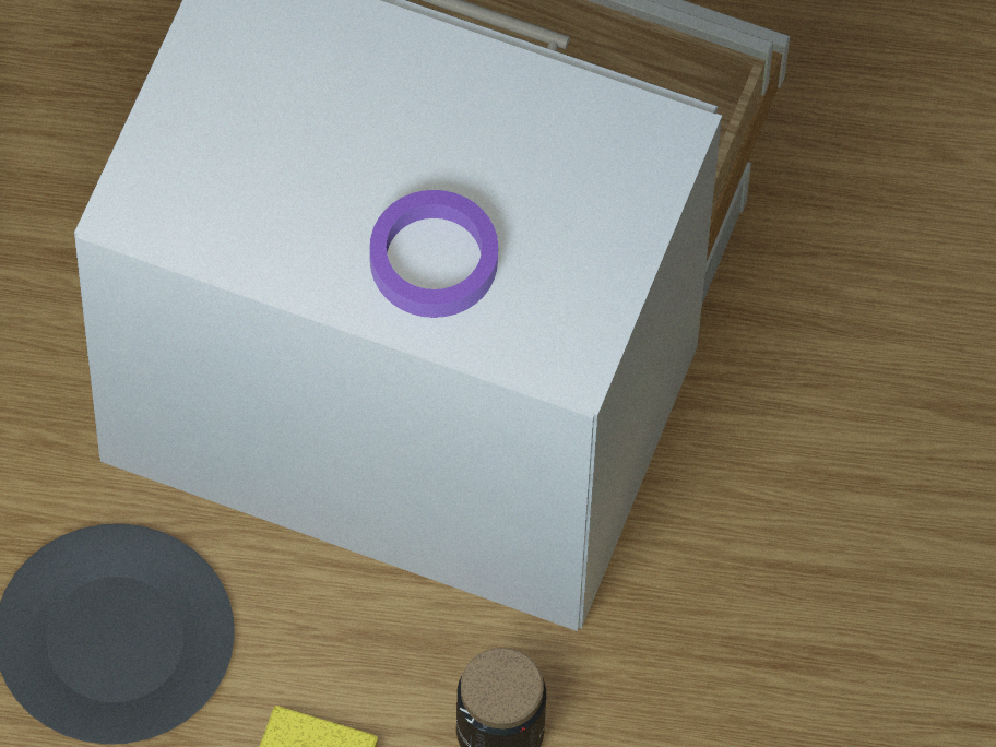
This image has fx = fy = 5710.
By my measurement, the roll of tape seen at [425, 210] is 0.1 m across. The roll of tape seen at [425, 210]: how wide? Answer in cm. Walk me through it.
Physical size ≈ 10.0 cm, as given
So the width is 10.0 cm.
